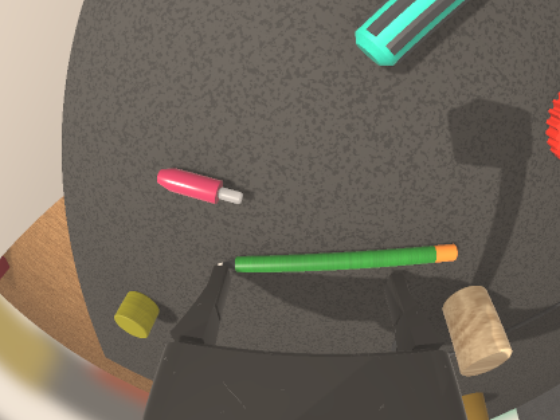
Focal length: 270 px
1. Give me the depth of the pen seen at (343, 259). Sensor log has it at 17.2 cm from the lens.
17.2 cm.
